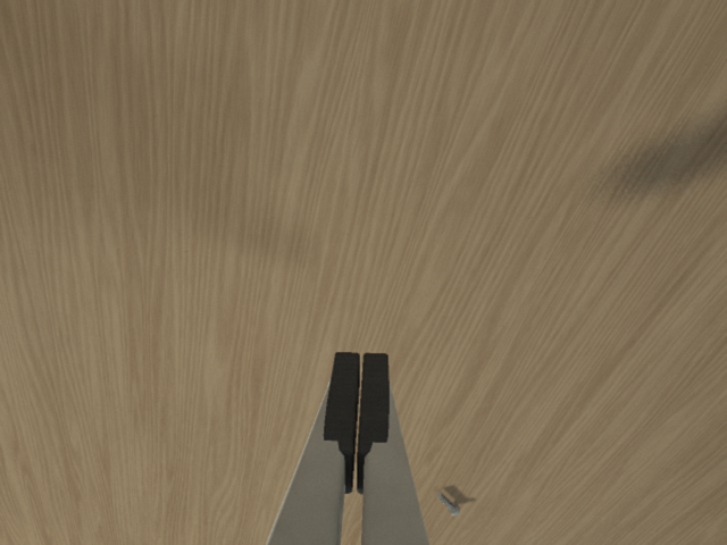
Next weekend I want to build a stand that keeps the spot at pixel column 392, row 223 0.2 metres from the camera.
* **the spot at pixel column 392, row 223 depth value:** 0.156 metres.
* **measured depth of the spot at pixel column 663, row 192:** 0.147 metres.
